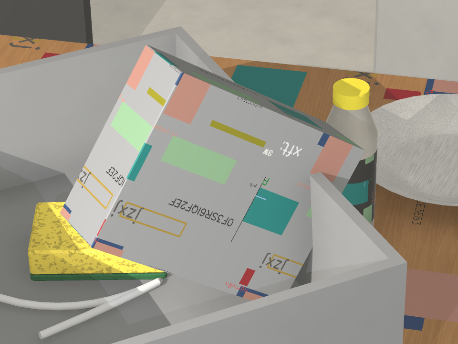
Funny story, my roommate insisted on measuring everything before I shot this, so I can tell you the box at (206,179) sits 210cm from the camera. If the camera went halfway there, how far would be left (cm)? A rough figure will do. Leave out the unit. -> 105
